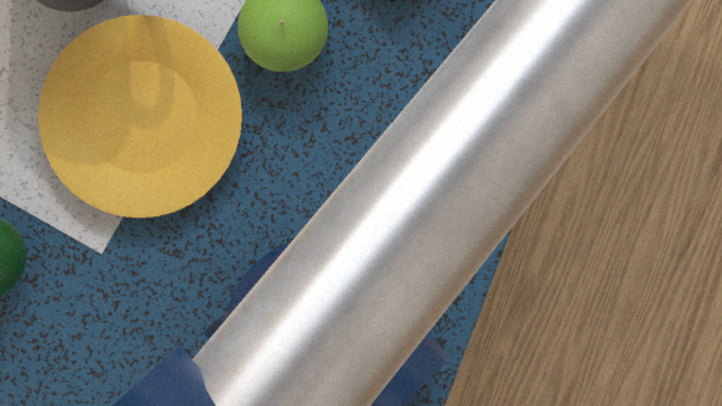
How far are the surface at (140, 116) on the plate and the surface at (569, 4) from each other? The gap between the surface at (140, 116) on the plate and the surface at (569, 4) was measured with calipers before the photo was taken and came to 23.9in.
23.9in

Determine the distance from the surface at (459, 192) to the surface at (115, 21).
About 24.8in

